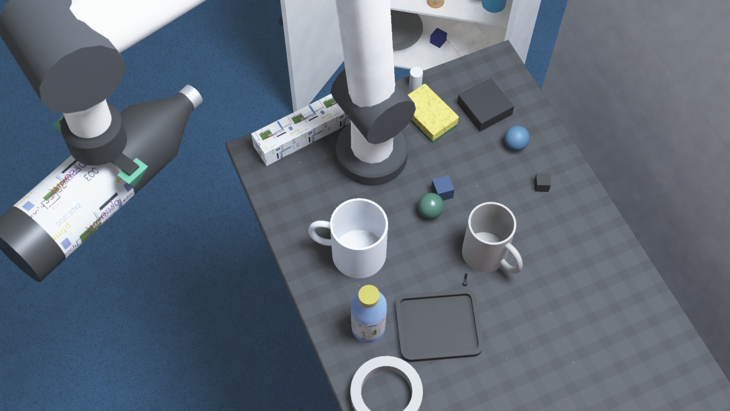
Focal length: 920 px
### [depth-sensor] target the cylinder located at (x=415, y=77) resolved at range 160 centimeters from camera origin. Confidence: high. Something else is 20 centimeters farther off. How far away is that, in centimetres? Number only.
180

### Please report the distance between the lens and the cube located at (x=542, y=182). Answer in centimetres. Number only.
151.8

